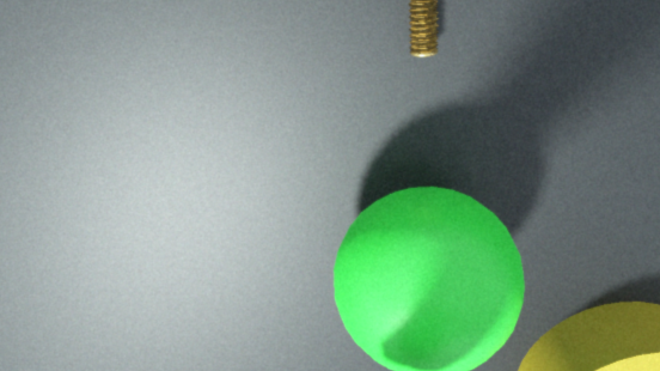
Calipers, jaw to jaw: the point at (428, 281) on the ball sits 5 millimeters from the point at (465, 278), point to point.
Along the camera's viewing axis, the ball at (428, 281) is 81 millimeters out.
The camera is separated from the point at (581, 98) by 97 millimeters.
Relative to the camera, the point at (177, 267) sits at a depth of 111 millimeters.
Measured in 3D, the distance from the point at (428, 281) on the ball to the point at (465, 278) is 5 millimeters.
